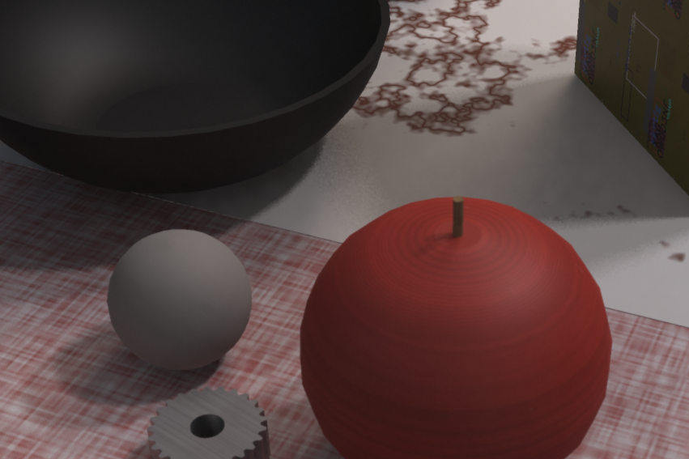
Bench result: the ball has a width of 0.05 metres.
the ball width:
0.05 metres
